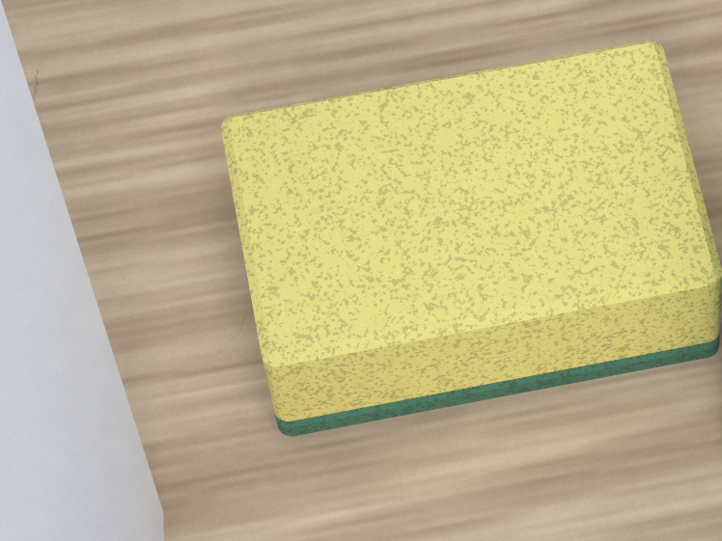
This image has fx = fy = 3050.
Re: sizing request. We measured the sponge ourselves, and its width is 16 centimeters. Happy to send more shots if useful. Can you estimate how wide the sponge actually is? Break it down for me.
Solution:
Physical size ≈ 16.0 cm (from the question)
No estimate is needed, so the answer is 16.0 cm.
